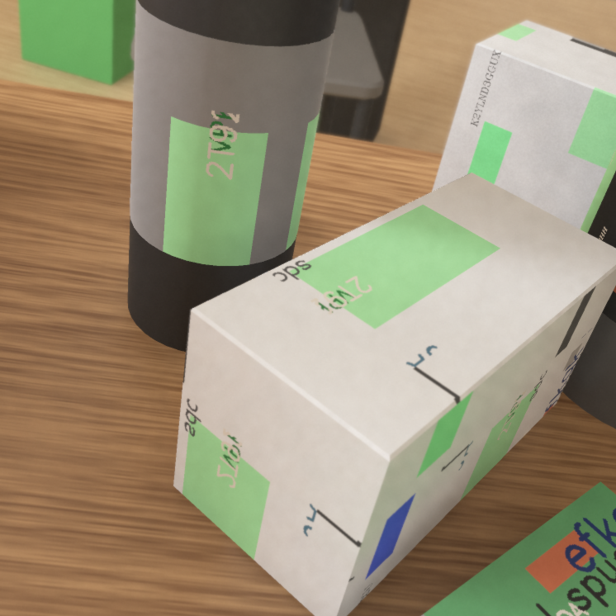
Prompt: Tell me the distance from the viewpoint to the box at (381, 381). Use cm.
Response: approx. 18.3 cm

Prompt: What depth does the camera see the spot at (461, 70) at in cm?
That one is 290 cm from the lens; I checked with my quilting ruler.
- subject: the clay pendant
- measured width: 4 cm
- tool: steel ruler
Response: 290 cm

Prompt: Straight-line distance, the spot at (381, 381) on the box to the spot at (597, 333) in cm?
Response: approx. 13.3 cm

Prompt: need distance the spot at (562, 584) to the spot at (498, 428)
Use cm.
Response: approx. 5 cm

